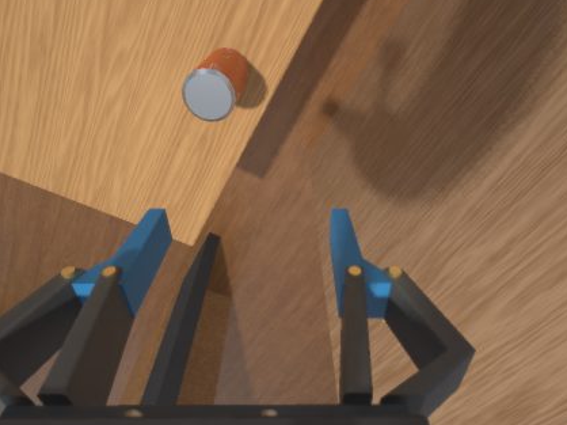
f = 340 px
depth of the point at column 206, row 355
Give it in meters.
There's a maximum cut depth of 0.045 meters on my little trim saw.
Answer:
1.424 meters
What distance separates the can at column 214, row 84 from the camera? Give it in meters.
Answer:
0.333 meters
